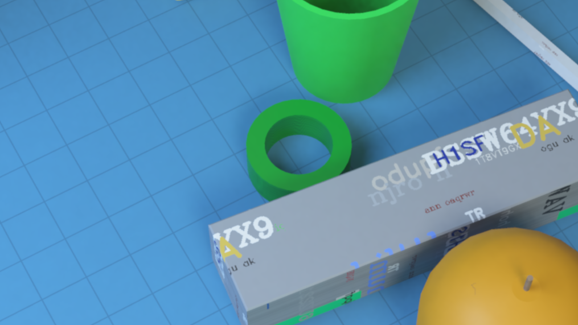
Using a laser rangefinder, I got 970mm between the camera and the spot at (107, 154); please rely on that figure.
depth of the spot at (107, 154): 970mm
